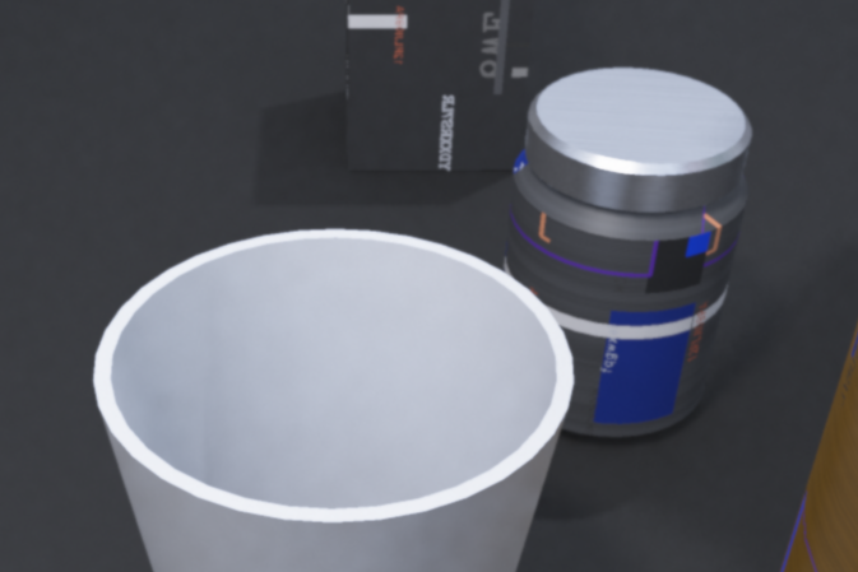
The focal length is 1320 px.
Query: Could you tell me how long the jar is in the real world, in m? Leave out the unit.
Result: 0.106
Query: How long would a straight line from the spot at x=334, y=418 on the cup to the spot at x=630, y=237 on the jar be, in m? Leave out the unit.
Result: 0.098
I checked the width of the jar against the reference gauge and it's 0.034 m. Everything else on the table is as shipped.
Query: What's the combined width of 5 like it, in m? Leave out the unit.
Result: 0.17
